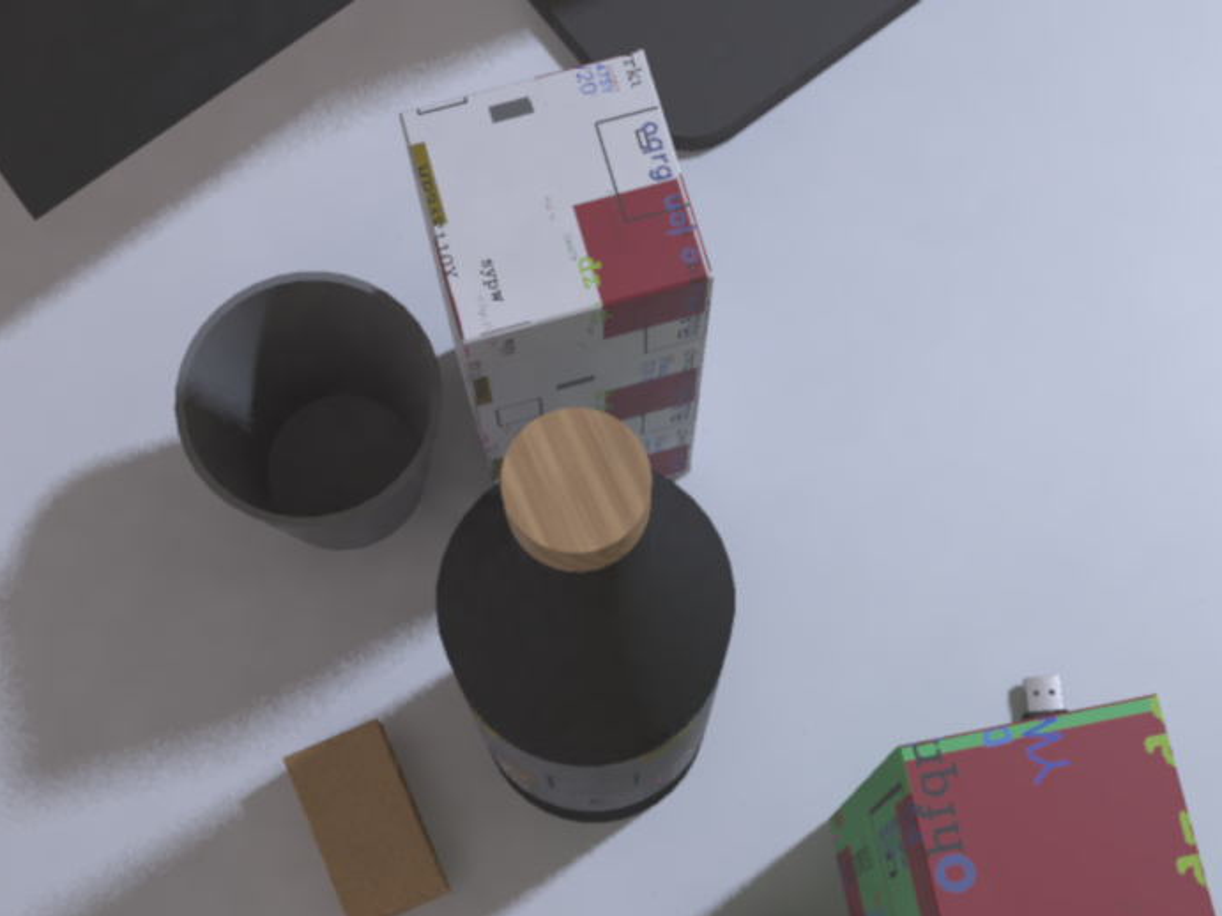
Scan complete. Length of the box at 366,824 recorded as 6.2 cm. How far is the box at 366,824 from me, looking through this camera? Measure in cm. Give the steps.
Real size = 6.2 cm (from the question)
Edges: (330, 738), (402, 913)
Size in the image = √((402 − 330)² + (913 − 738)²) = 189 px
Focal length ≈ 2070 px
Depth = focal length × real size / size in the image = 2070 × 6.2 / 189 = 67.9 cm
